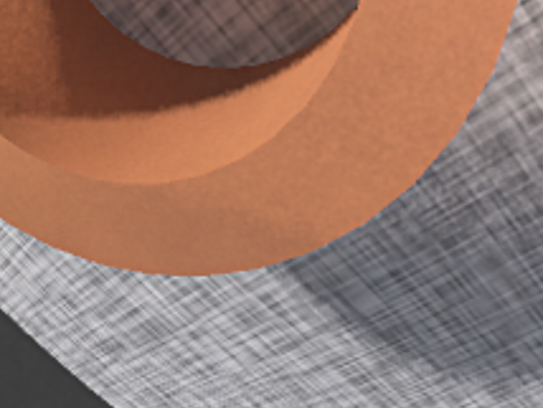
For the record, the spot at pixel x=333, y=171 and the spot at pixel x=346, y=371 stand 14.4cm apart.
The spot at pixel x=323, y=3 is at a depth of 15.4cm.
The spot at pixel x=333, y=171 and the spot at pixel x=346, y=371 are 14.4cm apart.
